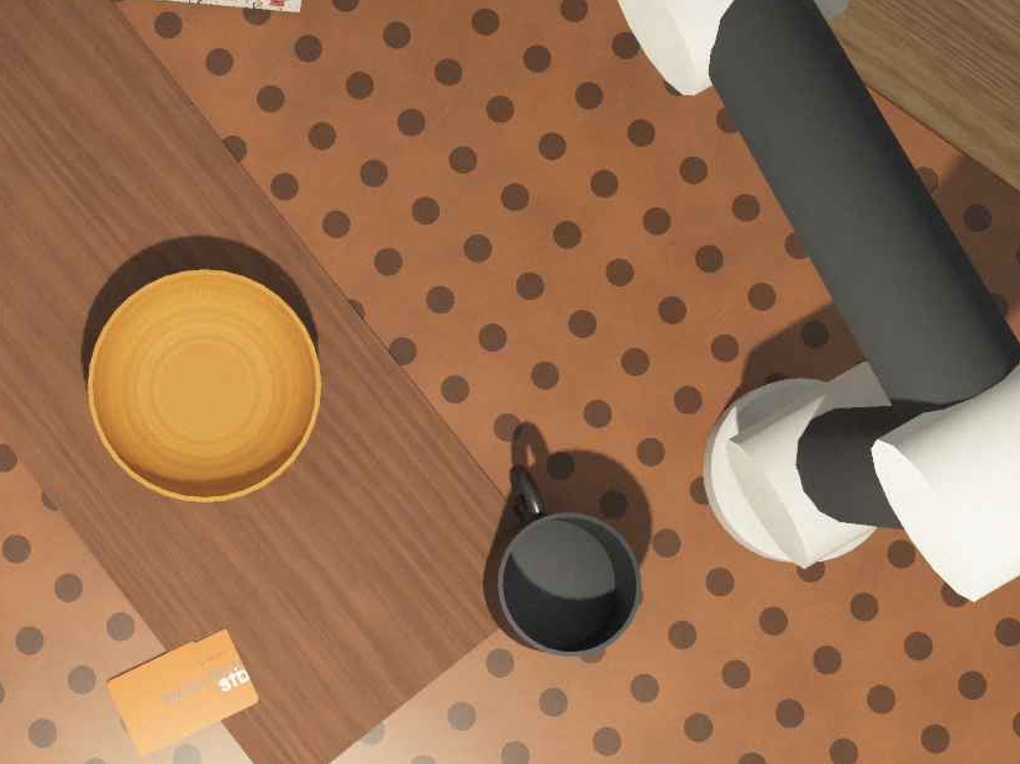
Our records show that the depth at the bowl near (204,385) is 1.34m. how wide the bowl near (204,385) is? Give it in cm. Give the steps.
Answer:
Depth = 134.0 cm (as stated)
Edges: (122, 304), (286, 467)
Size in pixels = √((286 - 122)² + (467 - 304)²) = 231 px
Focal length ≈ 2500 px
True size = depth × size in pixels / focal length = 134.0 × 231 / 2500 = 12.4 cm
